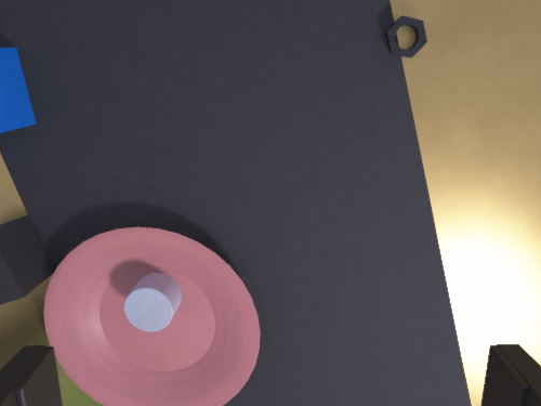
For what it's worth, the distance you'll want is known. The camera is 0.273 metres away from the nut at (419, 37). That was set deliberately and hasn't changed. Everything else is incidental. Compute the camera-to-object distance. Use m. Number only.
0.273
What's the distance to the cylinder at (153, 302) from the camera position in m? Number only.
0.312
